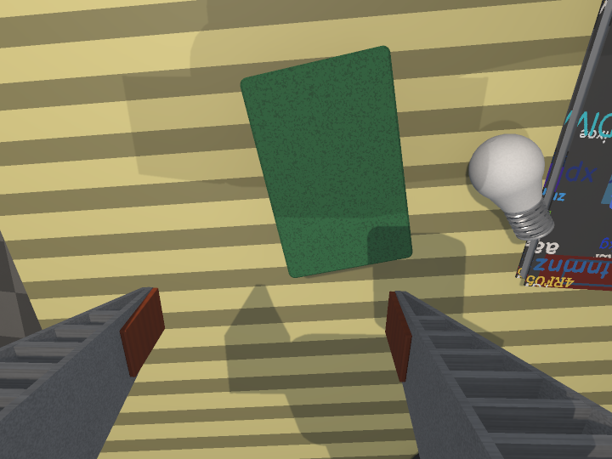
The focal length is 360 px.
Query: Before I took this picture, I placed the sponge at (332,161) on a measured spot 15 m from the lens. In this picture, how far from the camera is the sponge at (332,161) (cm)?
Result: That 15 m doesn't fit this picture. I'd estimate 14.6 centimeters.
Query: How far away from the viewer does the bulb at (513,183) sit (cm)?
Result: Depth: 14.7 centimeters.
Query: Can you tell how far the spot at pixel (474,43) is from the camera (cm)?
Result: I'd estimate 15.4 centimeters.
